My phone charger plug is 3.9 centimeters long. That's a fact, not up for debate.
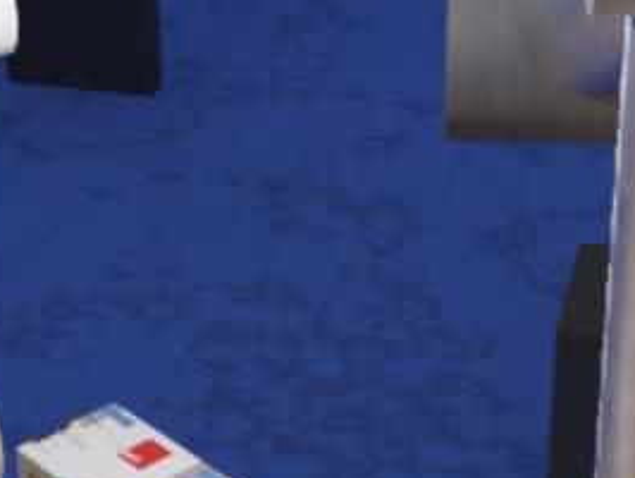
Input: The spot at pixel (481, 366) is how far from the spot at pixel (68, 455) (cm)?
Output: 200.8 centimeters
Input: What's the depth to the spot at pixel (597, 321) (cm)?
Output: 238.5 centimeters
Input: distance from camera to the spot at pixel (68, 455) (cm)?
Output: 111.1 centimeters
